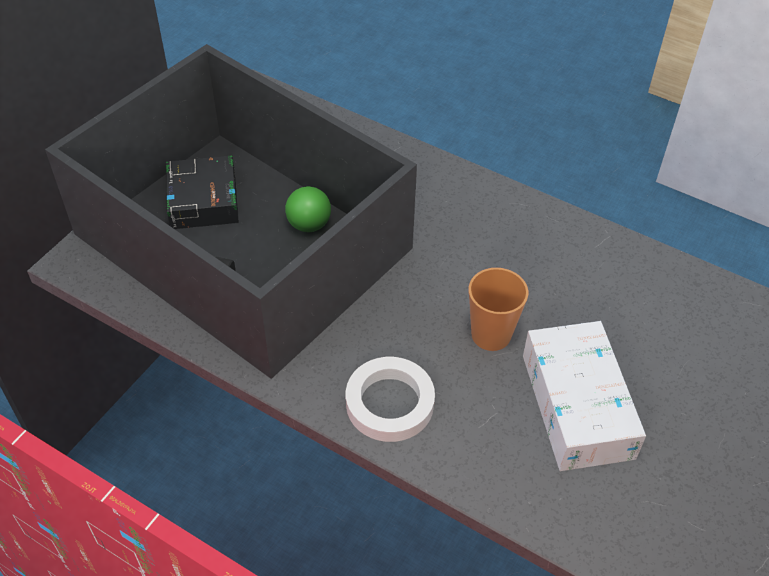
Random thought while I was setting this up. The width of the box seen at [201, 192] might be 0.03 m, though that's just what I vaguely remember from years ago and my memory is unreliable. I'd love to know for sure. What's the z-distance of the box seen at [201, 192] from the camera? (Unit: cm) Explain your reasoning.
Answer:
Real span ≈ 10.2 cm
Endpoints: (166, 195), (236, 189)
Apparent span = √((236 − 166)² + (195 − 189)²) = 70 px
Focal length ≈ 980 px
Distance from the camera = focal length × real span / apparent span = 980 × 10.2 / 70 = 142.8 cm
